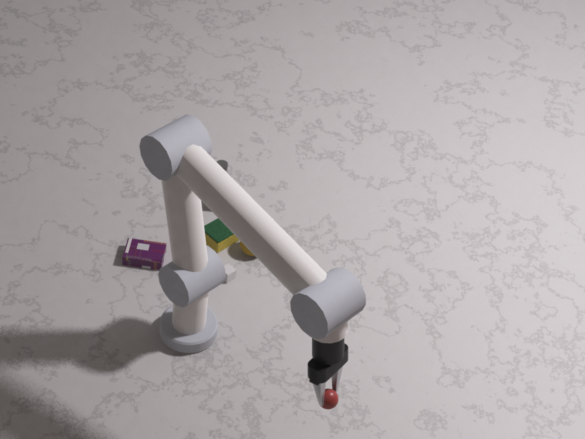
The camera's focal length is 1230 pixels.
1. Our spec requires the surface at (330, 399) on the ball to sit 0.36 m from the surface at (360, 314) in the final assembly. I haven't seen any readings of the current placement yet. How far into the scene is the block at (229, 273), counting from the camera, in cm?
Estimated at 295 centimeters.
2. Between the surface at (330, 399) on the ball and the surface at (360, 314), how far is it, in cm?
They're about 45 centimeters apart.
